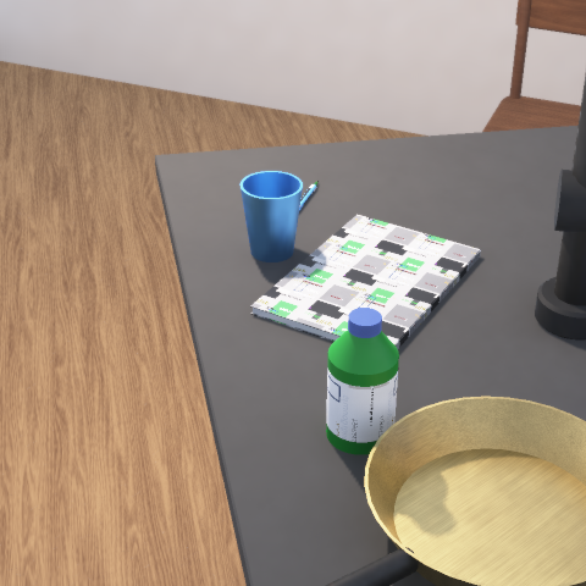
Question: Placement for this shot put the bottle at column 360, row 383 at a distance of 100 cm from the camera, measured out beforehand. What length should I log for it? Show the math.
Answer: Depth = 100.0 cm, as given
Opposite edges: (357, 454), (366, 308)
Size in the image = sqrt((366 - 357)^2 + (454 - 308)^2) = 146 px
Focal length ≈ 1110 px
Physical size = depth * size in the image / focal length = 100.0 * 146 / 1110 = 13.2 cm
